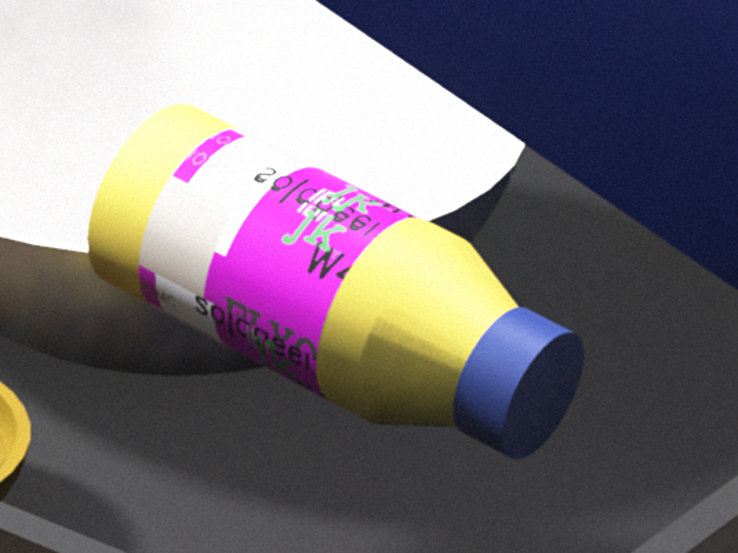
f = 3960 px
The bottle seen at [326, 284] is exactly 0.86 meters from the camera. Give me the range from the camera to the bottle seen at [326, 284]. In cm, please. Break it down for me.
Distance ≈ 86.0 cm (given)
Answer: 86.0 cm
